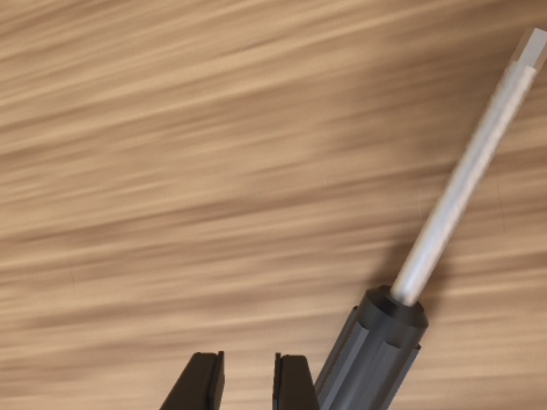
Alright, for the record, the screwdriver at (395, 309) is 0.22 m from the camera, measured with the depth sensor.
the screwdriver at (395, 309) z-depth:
0.22 m
